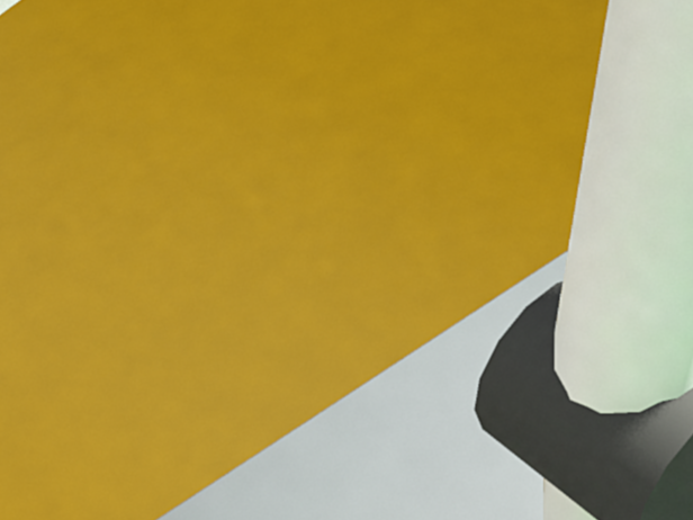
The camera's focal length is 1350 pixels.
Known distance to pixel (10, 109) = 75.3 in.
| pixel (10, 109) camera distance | 75.3 in. |
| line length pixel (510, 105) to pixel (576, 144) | 4.6 in. |
